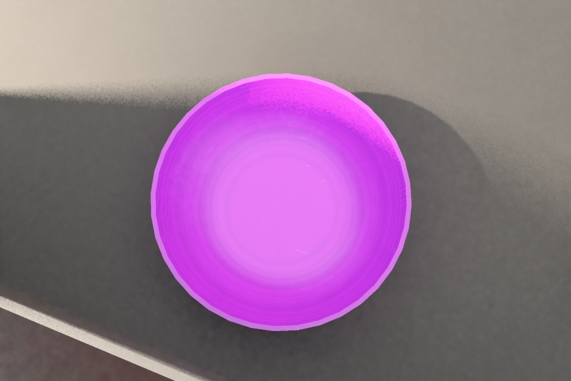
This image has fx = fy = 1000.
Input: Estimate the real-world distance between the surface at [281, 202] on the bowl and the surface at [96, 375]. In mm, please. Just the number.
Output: 163
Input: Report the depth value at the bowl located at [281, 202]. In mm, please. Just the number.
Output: 656
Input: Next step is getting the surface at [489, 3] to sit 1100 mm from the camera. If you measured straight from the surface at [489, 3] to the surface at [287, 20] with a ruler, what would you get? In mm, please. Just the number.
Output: 139
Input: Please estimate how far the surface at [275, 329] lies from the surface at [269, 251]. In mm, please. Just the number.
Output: 64
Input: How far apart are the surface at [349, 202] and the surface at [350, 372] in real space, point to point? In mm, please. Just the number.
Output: 110
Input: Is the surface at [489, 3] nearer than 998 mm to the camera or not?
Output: Yep
